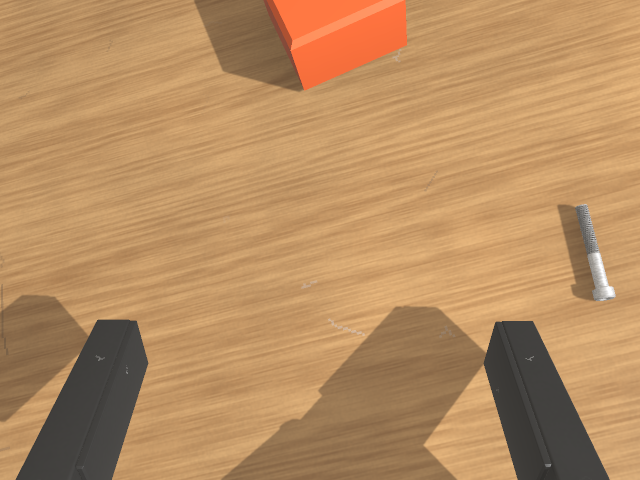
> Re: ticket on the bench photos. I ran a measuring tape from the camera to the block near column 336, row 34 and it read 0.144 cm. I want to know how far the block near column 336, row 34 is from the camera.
That 0.144 cm doesn't fit this picture. I'd estimate 0.144 metres.
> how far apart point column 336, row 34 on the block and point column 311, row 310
0.072 metres
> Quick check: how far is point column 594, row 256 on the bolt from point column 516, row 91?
0.051 metres
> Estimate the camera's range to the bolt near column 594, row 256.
0.129 metres
